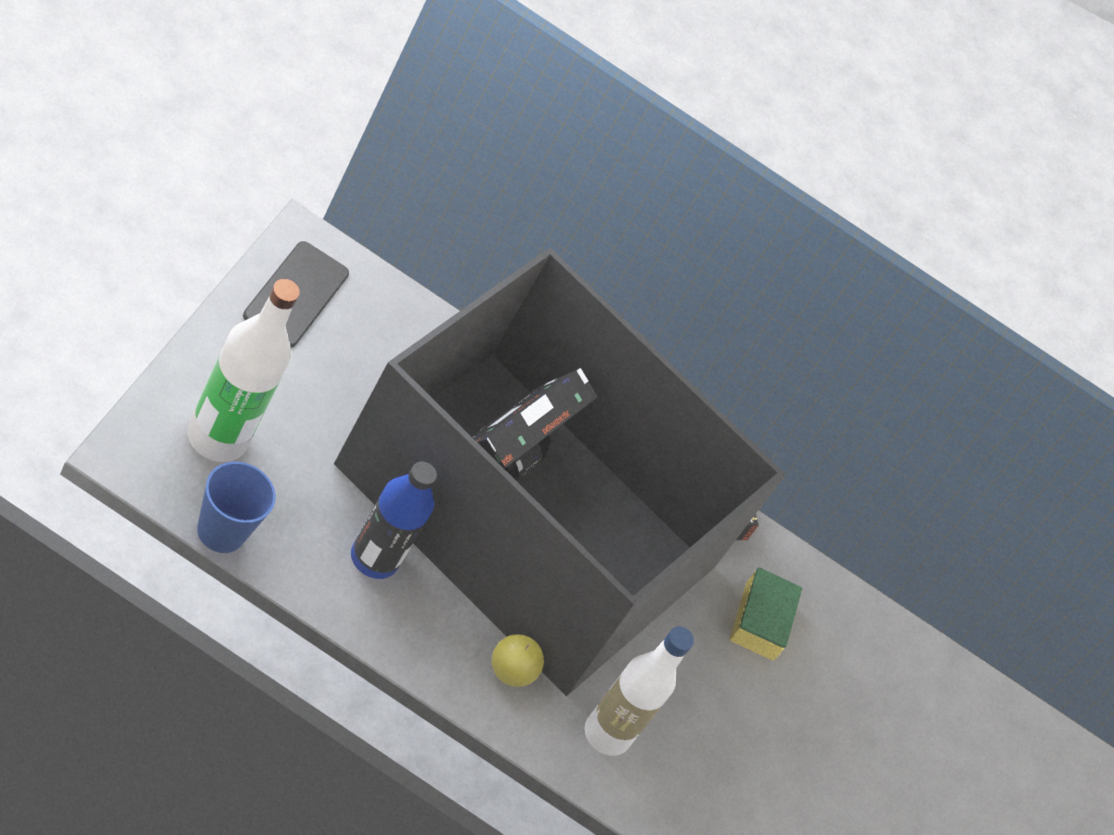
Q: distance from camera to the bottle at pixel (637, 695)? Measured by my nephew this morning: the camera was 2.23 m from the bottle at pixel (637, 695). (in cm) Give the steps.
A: Depth ≈ 223.0 cm (your figure)
No estimate is needed, so the answer is 223.0 cm.
